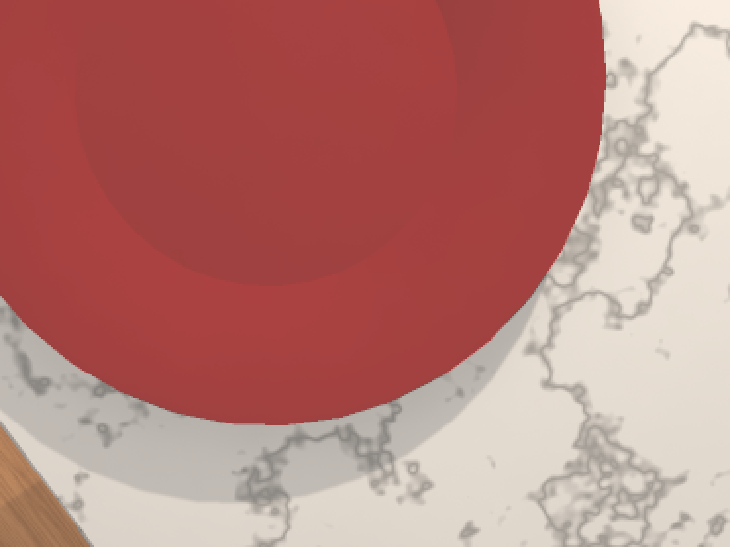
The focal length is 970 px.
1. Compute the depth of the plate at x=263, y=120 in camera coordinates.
380 millimetres
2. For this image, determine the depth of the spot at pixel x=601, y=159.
394 millimetres
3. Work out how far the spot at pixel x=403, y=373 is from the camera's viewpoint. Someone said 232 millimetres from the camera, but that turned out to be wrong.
383 millimetres
